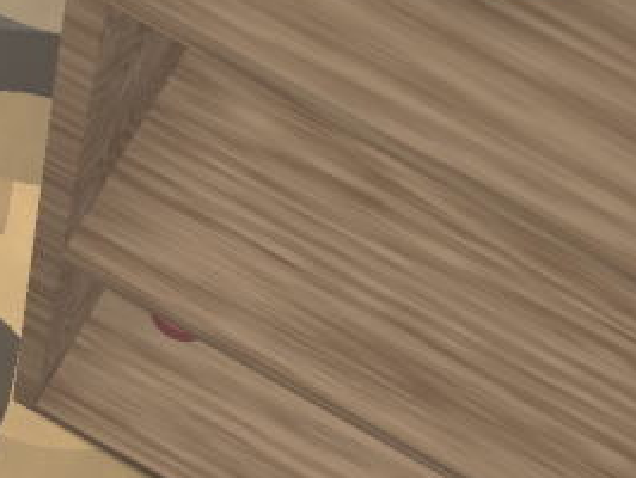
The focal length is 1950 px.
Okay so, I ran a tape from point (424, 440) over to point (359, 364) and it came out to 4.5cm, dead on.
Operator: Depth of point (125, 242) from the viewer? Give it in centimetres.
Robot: 88.4cm
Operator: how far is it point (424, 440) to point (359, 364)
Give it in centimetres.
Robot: 4.5cm
